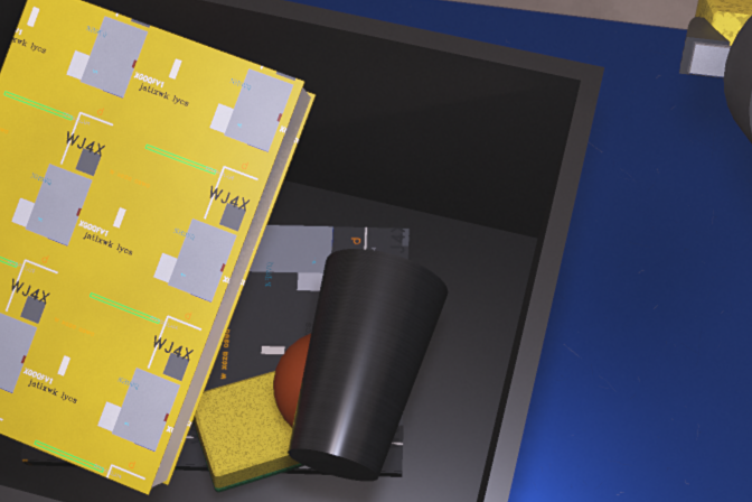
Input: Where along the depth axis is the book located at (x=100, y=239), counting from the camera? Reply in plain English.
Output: Estimated at 58.9 centimeters.
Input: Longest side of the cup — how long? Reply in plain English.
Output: Looks like 12.3 centimeters.
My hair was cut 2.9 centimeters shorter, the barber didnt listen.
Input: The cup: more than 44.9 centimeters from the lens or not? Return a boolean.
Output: true
